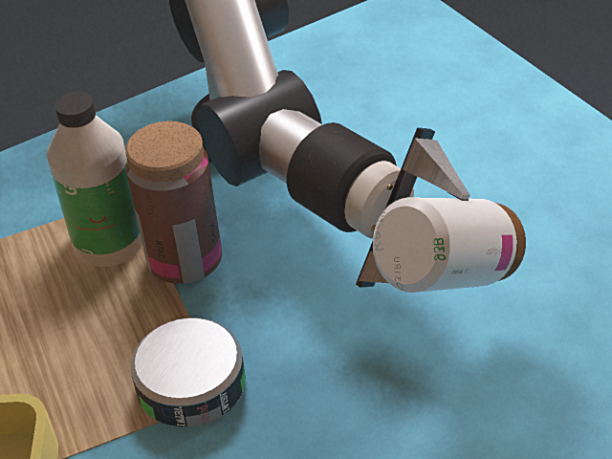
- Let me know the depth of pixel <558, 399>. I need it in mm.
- 842 millimetres
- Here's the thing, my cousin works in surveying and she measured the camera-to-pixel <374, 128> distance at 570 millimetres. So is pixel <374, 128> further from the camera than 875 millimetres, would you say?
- no
